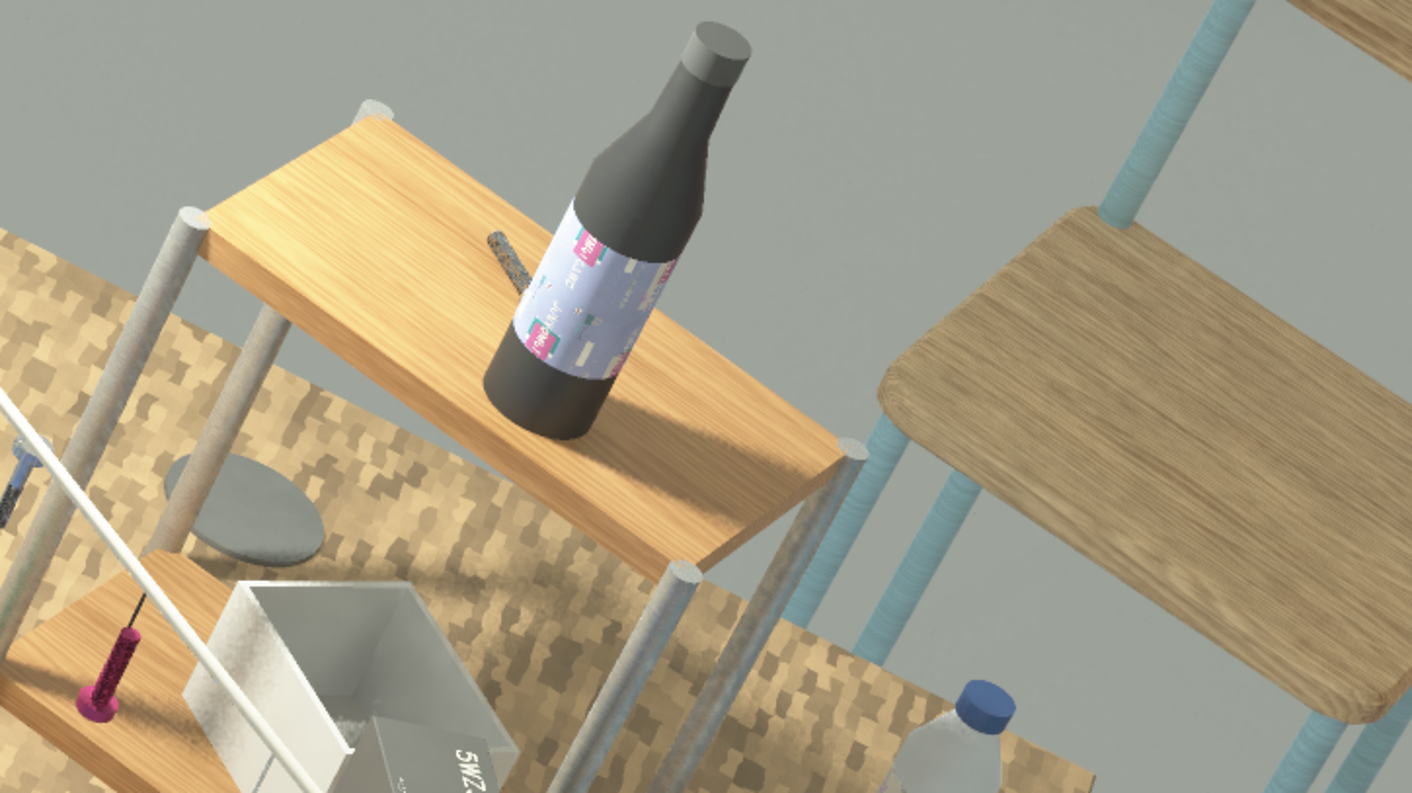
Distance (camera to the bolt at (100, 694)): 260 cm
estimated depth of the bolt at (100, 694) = 260 cm
